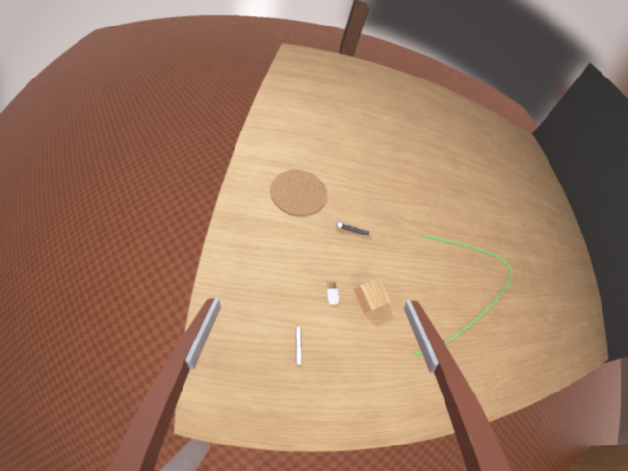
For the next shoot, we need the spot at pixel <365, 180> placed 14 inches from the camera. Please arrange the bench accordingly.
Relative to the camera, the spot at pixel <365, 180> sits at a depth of 19 inches.
